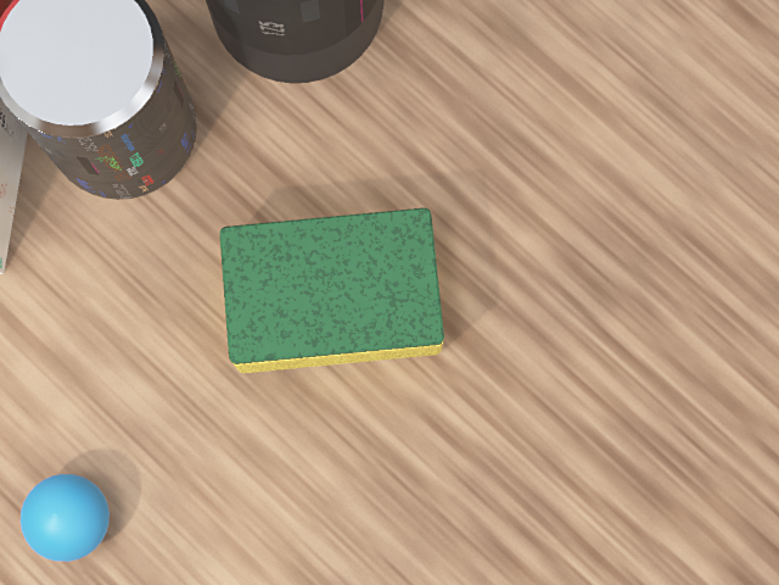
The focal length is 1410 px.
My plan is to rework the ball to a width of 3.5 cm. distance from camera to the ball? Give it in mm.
628 millimeters
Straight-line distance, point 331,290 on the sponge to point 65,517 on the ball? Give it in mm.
156 millimeters
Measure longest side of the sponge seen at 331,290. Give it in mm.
98 millimeters
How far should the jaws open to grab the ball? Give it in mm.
39 millimeters
